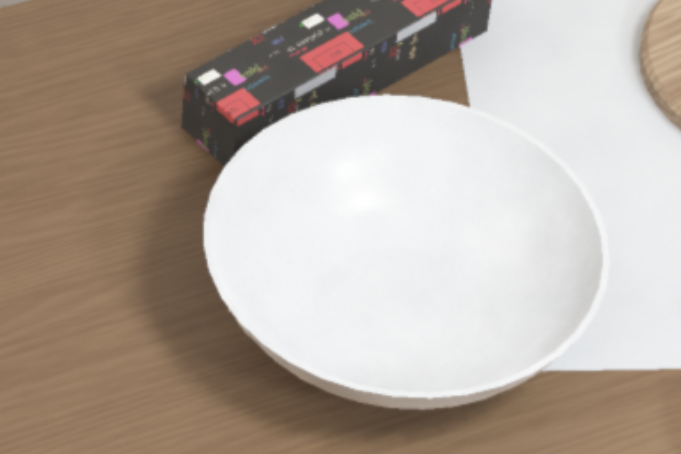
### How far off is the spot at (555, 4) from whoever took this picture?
about 164 centimeters

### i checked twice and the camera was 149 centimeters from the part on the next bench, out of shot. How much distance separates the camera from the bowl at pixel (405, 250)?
about 151 centimeters

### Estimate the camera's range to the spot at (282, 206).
about 150 centimeters

